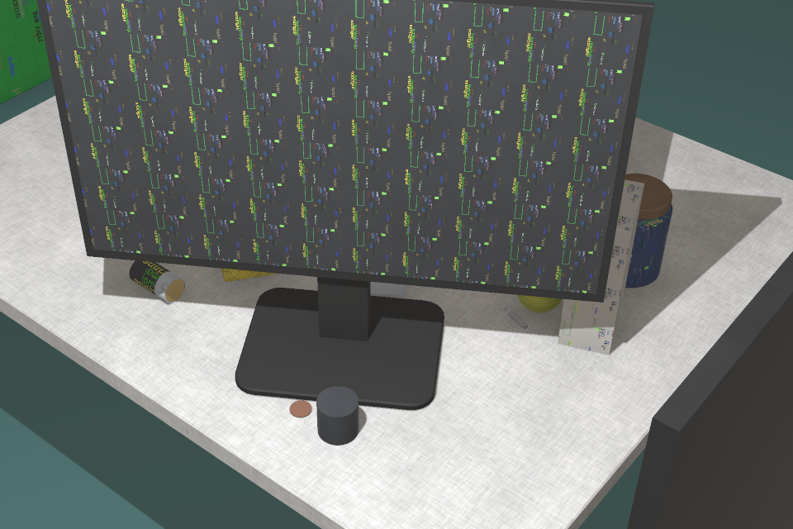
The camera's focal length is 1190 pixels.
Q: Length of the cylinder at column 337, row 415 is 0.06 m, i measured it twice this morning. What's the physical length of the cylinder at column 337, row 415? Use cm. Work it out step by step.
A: Real size = 6.0 cm (from the question)
No estimate is needed, so the answer is 6.0 cm.
